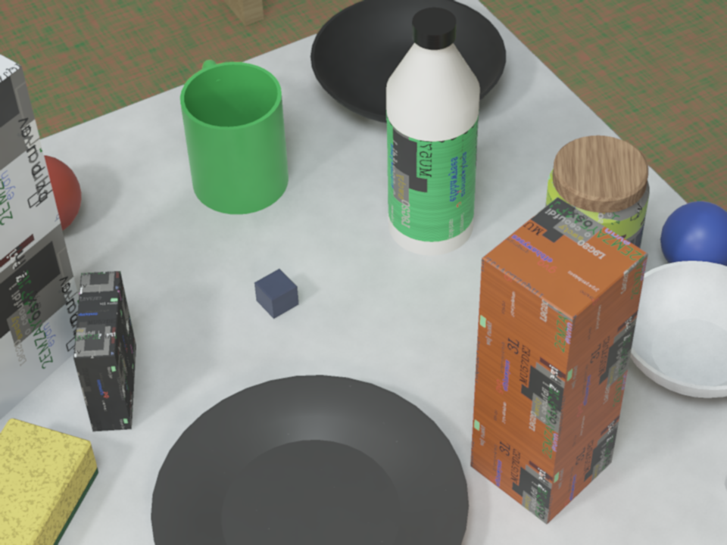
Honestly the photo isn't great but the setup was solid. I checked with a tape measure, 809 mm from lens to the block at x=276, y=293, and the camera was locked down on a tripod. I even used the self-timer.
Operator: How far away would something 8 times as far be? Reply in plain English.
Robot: That comes to 6472 mm.
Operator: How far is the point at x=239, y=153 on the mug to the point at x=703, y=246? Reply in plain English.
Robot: It comes to 257 mm.
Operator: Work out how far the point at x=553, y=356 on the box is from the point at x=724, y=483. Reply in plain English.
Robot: Straight line: 157 mm.
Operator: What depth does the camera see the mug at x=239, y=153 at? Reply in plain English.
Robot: 837 mm from the camera.
